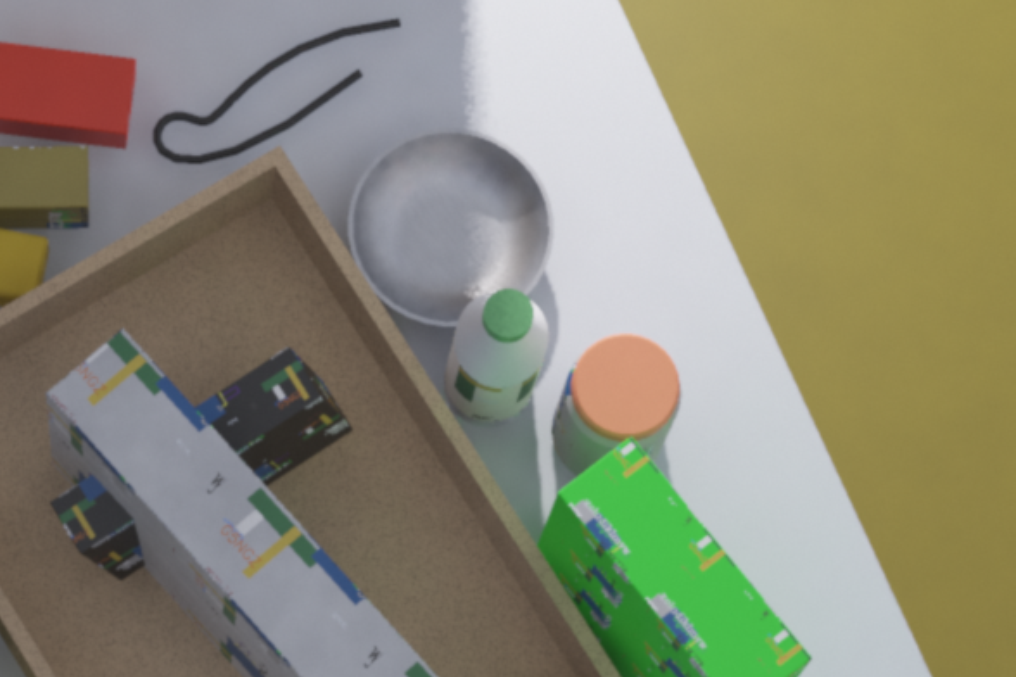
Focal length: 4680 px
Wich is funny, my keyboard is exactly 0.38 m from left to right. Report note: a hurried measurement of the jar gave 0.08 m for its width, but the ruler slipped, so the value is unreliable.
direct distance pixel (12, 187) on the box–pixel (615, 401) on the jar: 0.4 m
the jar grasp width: 0.07 m
